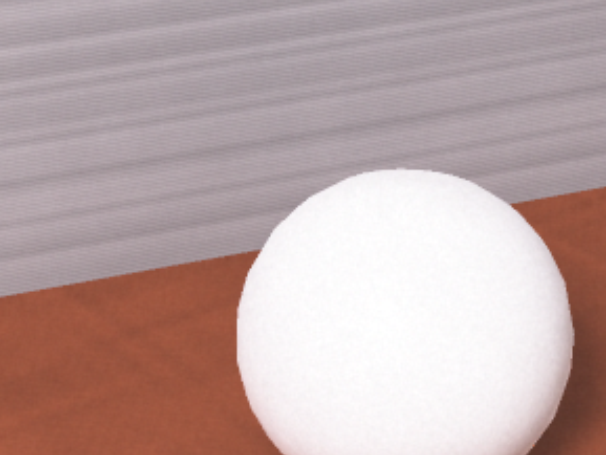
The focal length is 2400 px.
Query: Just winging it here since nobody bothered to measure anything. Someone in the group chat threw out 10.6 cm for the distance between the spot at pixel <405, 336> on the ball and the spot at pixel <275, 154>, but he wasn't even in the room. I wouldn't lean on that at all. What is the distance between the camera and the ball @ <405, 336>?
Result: About 28.5 cm from the camera.
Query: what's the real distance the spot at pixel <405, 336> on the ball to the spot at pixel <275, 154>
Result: It comes to 9 cm.
